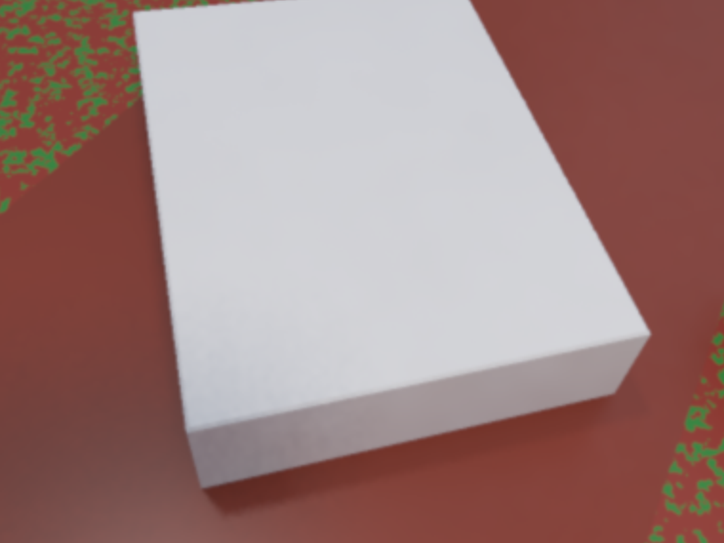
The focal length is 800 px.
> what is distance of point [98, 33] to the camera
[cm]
30.9 centimetres.
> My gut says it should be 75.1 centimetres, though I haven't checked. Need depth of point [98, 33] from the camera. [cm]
30.9 centimetres.
